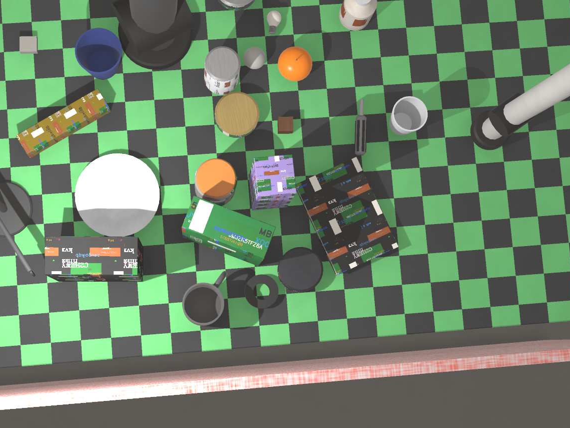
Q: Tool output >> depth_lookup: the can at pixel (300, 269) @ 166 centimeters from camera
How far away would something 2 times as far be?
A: 332 centimeters.
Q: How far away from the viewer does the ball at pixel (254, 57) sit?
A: 168 centimeters.
